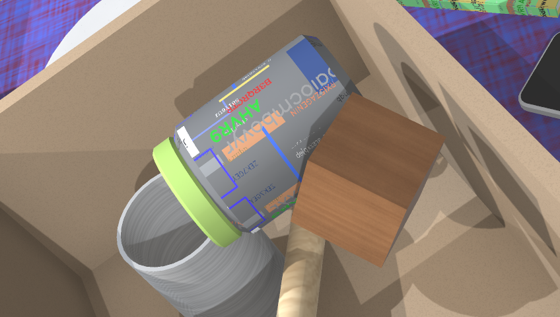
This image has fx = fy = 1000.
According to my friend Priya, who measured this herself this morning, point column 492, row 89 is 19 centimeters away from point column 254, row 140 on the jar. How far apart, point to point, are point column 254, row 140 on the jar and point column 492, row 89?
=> 19 centimeters
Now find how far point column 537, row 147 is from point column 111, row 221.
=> 30 centimeters
